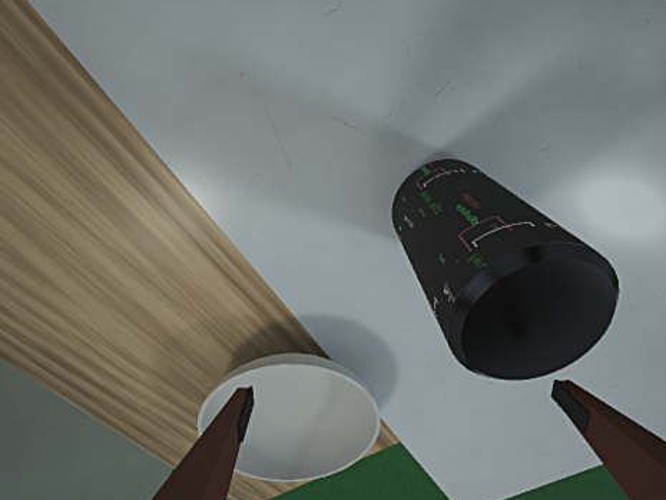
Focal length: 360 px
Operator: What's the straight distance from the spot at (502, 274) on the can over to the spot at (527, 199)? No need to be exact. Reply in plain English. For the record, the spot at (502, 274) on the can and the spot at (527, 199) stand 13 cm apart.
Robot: The direct distance between the spot at (502, 274) on the can and the spot at (527, 199) works out to 13 cm.
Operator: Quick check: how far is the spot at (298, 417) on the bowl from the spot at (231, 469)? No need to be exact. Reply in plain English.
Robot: The straight-line distance between the spot at (298, 417) on the bowl and the spot at (231, 469) is 21 cm.
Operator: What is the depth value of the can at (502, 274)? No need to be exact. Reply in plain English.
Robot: Measured from the camera, the can at (502, 274) is 11 cm away.
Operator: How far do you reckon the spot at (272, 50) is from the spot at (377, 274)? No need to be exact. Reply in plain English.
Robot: The spot at (272, 50) and the spot at (377, 274) are 14 cm apart.
